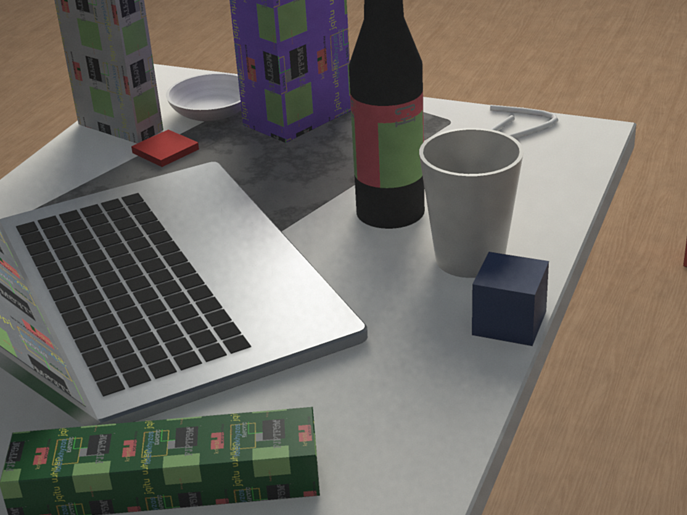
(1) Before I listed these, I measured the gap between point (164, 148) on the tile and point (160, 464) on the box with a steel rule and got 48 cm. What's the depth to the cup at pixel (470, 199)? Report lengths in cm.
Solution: 86.2 cm
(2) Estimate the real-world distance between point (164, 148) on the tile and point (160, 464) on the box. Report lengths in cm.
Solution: 48 cm
